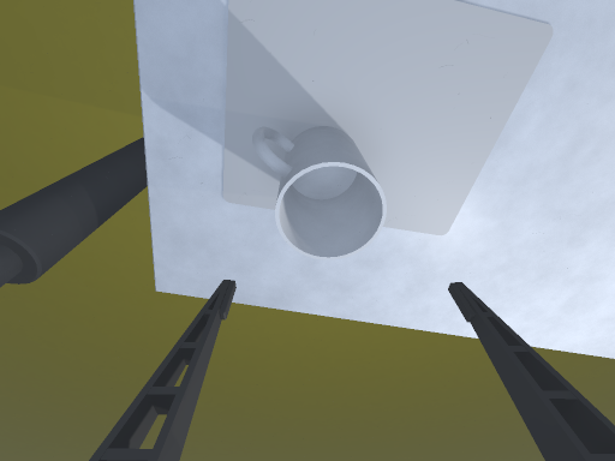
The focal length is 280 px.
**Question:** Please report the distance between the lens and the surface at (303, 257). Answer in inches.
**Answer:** 14.9 inches.

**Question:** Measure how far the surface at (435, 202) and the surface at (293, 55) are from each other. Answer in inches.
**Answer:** 8.7 inches.

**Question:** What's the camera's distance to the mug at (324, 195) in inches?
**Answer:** 12.7 inches.

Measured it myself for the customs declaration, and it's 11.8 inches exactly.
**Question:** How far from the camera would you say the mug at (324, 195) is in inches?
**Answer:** 11.8 inches.

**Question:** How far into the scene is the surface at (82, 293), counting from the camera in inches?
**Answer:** 58.3 inches.

